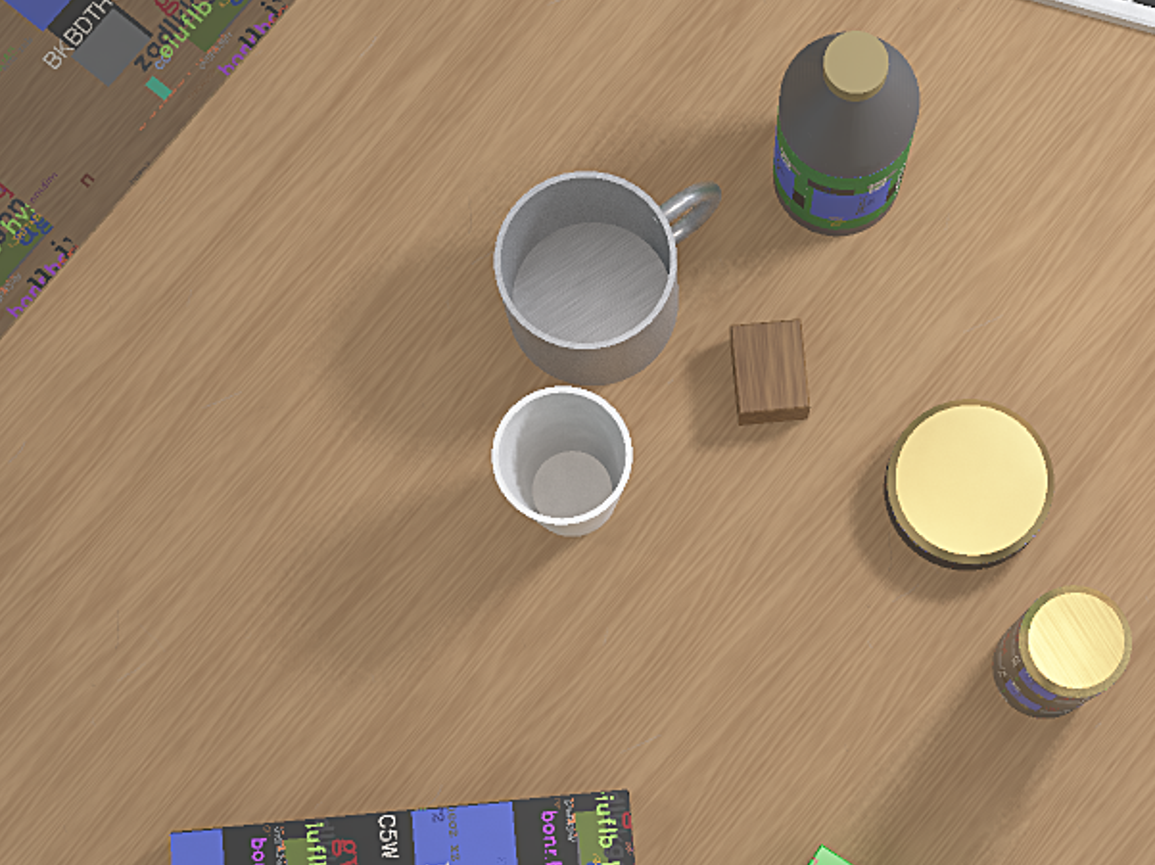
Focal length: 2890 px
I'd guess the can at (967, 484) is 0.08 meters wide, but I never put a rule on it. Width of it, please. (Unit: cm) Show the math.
Distance from the camera ≈ 146.2 cm
Opposite edges: (885, 485), (1052, 485)
Size in pixels = 1052 - 885 = 167 px
True size = distance from the camera * size in pixels / focal length = 146.2 * 167 / 2890 = 8.4 cm
